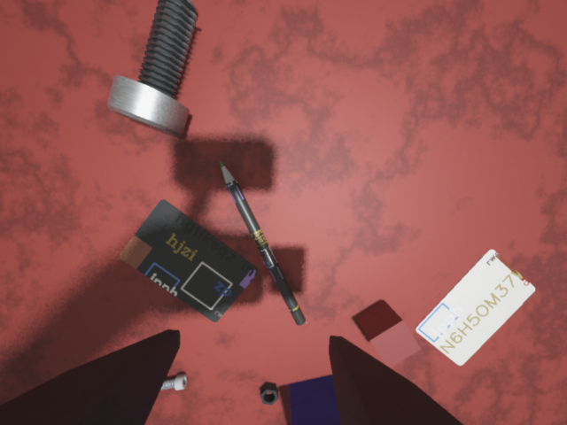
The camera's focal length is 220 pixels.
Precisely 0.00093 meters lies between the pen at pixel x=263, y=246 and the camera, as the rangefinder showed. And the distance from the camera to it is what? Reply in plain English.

Roughly 0.153 meters. The 0.00093 meters figure must have the wrong number or unit.

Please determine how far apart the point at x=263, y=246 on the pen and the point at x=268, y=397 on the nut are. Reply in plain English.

It comes to 0.126 meters.

